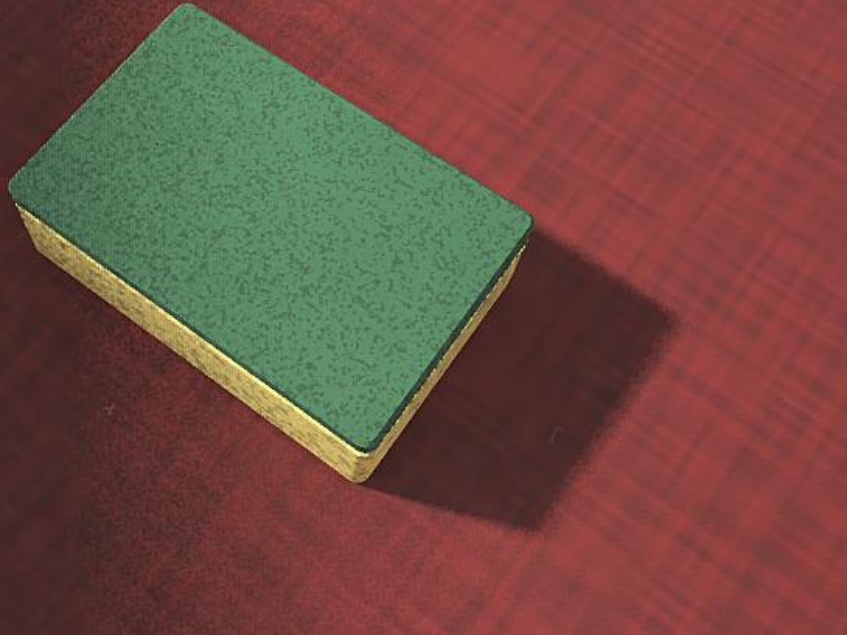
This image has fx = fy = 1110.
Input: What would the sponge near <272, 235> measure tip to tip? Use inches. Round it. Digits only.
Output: 4
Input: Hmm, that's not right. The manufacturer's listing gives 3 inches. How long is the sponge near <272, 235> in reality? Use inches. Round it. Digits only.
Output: 3
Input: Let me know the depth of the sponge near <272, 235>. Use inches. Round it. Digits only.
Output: 7
